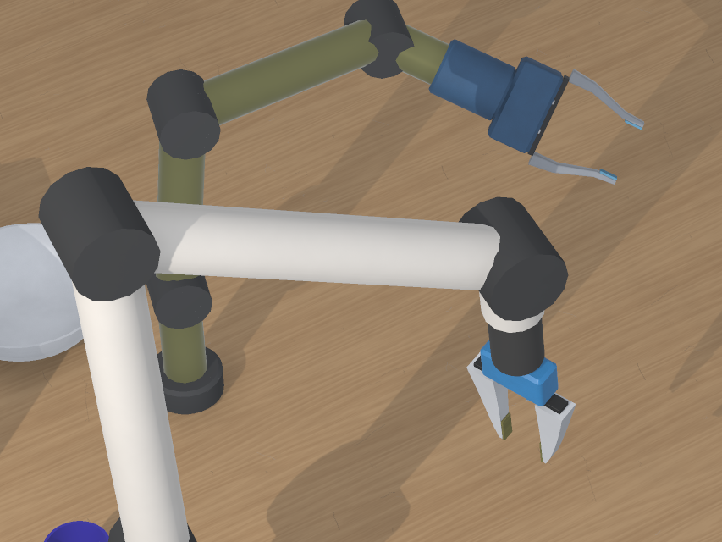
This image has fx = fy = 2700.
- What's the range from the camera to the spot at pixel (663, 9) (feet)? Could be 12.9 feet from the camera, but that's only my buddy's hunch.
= 11
